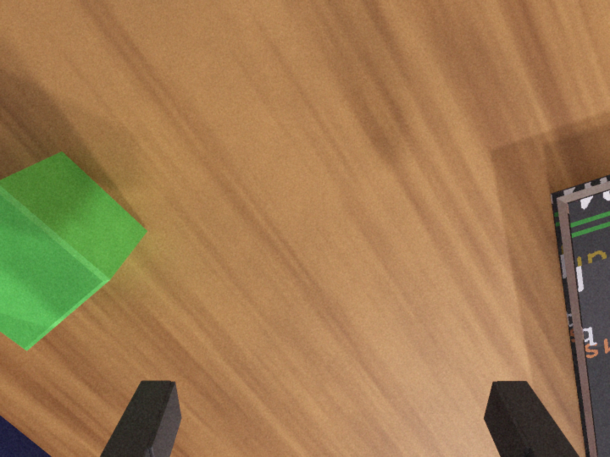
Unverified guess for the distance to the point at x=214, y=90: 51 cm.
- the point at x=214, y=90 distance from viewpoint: 14.4 cm.
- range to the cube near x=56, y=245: 12.2 cm.
